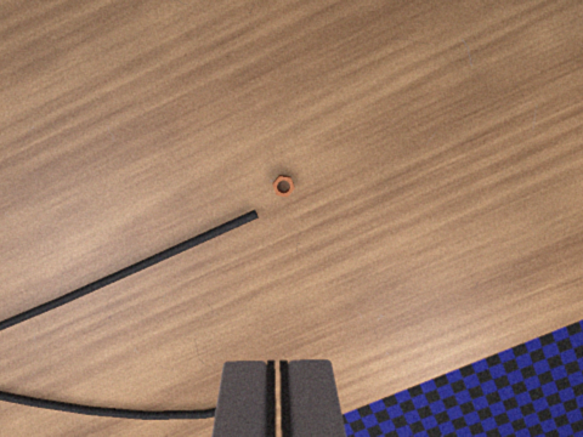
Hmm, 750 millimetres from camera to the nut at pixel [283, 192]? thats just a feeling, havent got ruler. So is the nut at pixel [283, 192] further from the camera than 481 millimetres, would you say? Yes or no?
no
